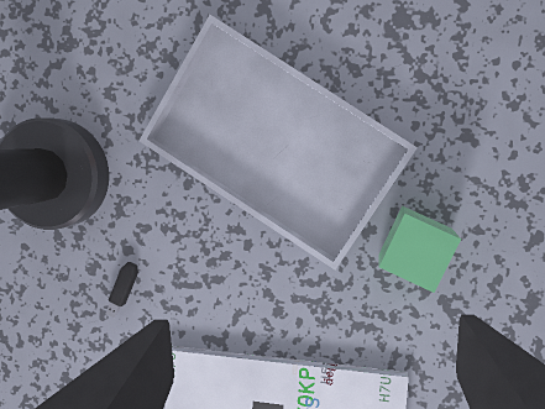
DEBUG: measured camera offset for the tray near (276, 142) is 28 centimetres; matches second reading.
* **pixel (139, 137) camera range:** 29.9 centimetres
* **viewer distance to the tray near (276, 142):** 28 centimetres
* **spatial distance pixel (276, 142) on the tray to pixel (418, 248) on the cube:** 9.8 centimetres
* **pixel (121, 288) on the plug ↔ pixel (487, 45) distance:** 24.9 centimetres
